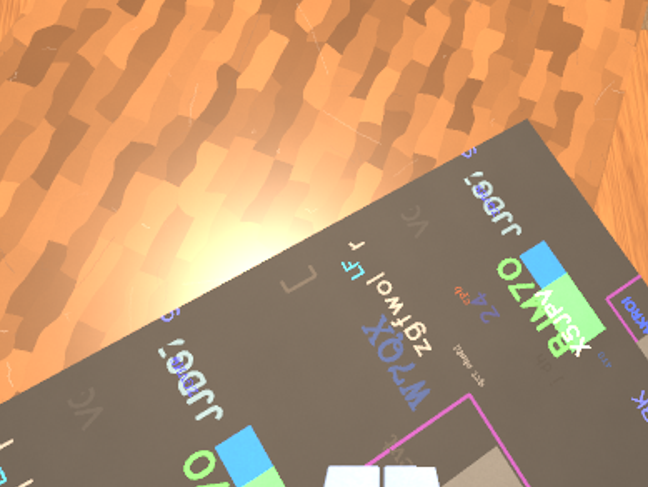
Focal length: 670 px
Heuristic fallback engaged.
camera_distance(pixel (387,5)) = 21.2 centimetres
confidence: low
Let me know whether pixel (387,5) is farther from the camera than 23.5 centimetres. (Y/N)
Y.
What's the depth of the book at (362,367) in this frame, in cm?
Looks like 22.2 centimetres.
